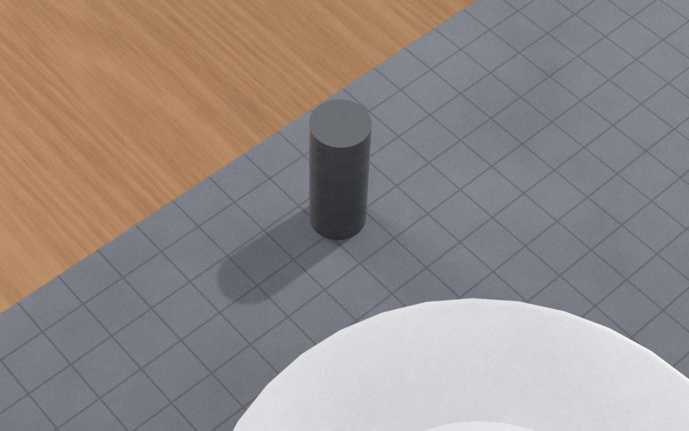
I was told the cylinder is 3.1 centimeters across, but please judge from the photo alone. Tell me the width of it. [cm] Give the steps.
Distance ≈ 49.8 cm
Edges: (309, 169), (368, 169)
Size in pixels = 368 - 309 = 59 px
Focal length ≈ 1250 px
True size = distance * size in pixels / focal length = 49.8 * 59 / 1250 = 2.4 cm
